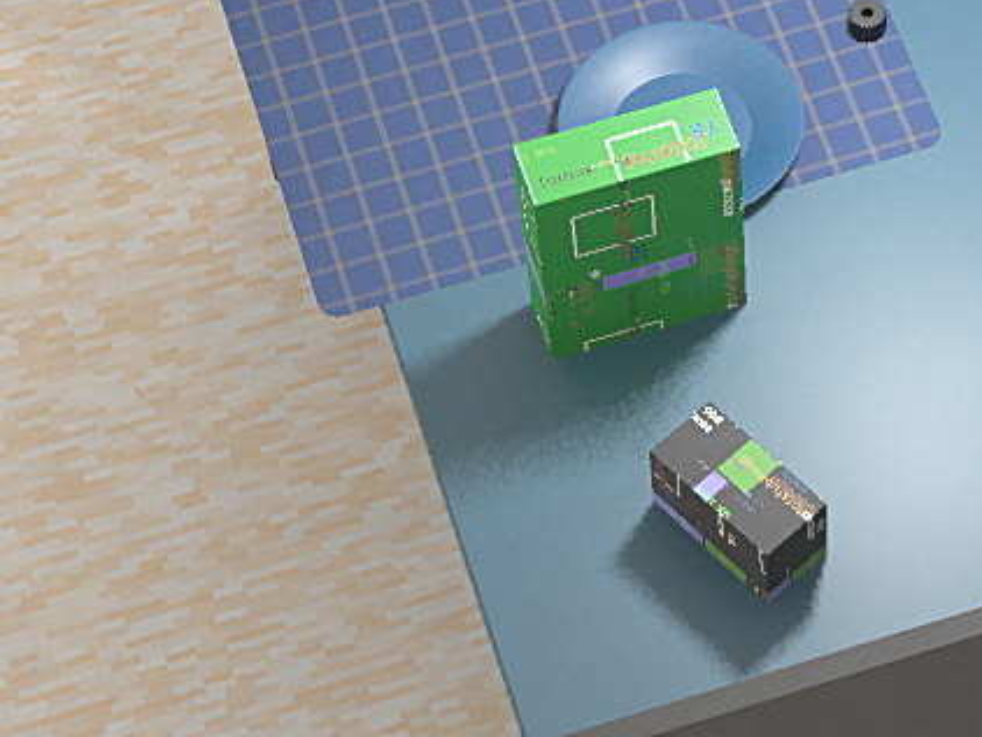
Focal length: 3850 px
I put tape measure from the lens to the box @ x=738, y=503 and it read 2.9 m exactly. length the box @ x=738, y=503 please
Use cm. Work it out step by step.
Depth = 290.0 cm (as stated)
Edge pixels: (668, 438), (810, 566)
Apparent size = sqrt((810 - 668)**2 + (566 - 438)**2) = 191 px
Real size = depth * apparent size / focal length = 290.0 * 191 / 3850 = 14.4 cm
